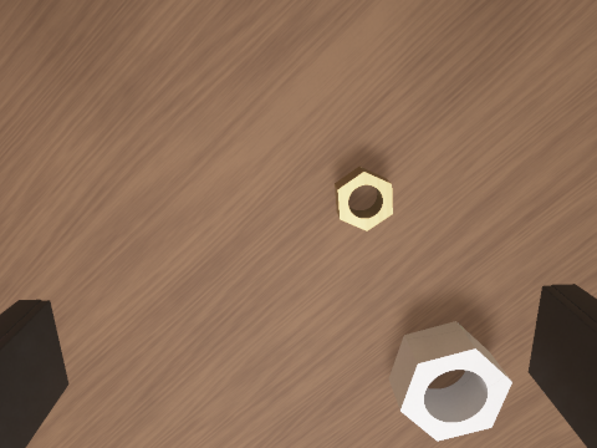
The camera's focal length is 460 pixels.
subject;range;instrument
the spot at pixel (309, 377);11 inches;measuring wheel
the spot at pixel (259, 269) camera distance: 10.1 inches
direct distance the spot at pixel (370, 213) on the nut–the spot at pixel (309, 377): 4.3 inches
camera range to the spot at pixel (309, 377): 11 inches
